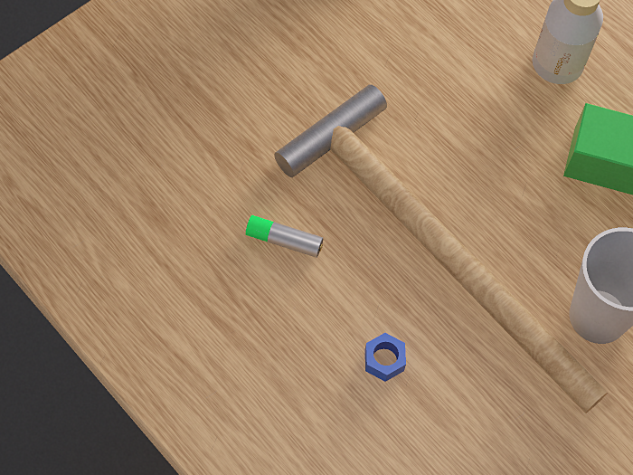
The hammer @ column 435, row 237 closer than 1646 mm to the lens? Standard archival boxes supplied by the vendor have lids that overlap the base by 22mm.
Yes

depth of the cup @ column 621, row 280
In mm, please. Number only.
1096

